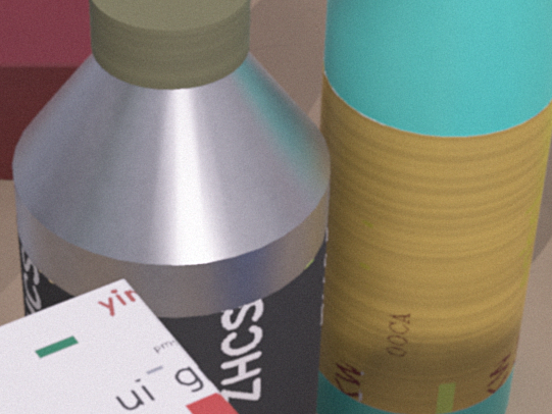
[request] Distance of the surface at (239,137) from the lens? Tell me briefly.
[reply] Relative to the camera, the surface at (239,137) sits at a depth of 33.6cm.
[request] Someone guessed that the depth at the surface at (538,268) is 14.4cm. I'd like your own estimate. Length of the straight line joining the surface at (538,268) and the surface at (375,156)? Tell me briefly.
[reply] As the crow flies, the surface at (538,268) to the surface at (375,156) is 11.9cm.
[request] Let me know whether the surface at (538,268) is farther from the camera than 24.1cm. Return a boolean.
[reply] true
